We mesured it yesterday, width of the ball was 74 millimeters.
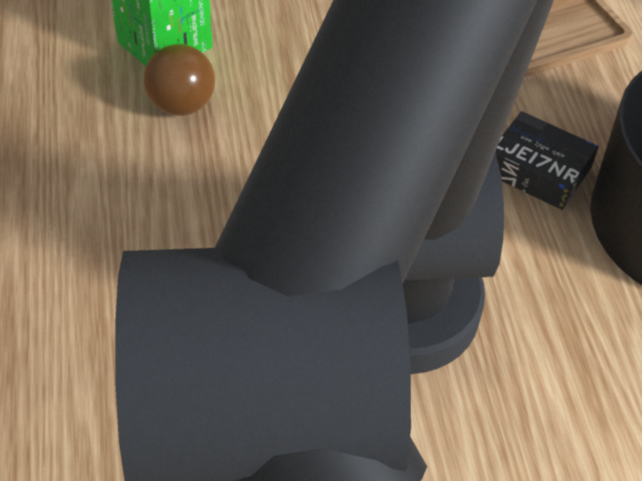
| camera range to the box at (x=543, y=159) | 1094 millimeters |
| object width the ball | 74 millimeters |
